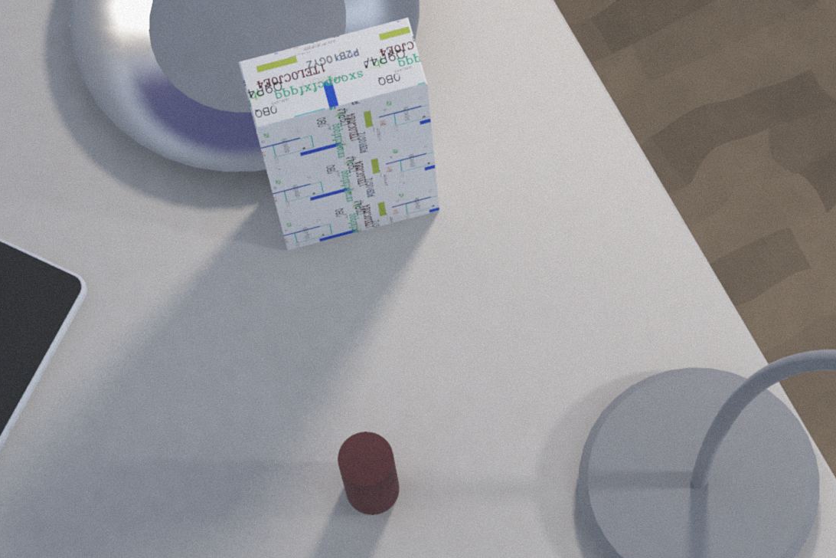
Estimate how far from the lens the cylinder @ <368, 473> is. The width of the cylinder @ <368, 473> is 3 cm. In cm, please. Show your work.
Real span = 3.0 cm (given)
Edges: (342, 478), (395, 468)
Apparent span = sqrt((395 - 342)**2 + (478 - 468)**2) = 54 px
Focal length ~ 2620 px
Depth = focal length * real span / apparent span = 2620 * 3.0 / 54 = 145.6 cm
